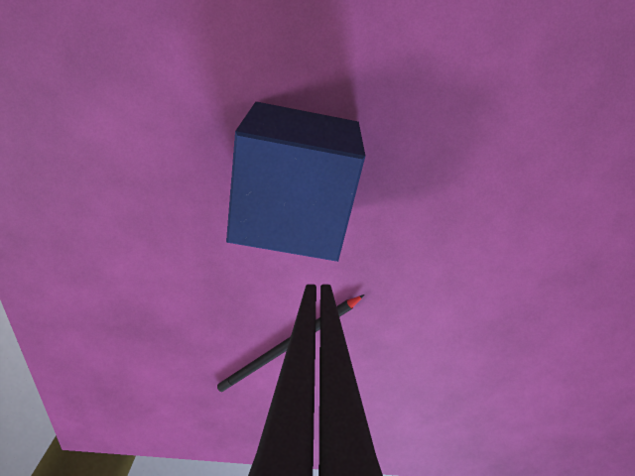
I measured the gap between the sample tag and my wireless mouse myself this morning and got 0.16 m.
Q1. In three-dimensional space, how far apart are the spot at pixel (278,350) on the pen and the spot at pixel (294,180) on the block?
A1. 0.159 m

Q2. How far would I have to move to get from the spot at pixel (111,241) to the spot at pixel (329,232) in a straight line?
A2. 0.152 m

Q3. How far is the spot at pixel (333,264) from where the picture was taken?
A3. 0.261 m

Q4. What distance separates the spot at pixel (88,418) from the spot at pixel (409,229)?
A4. 0.315 m

